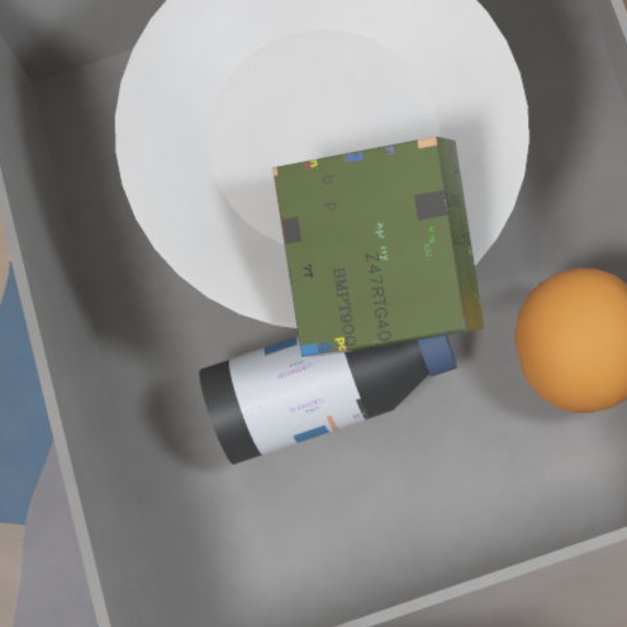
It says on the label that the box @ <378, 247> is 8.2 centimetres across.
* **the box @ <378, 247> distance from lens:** 99.9 centimetres
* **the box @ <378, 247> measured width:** 8.2 centimetres
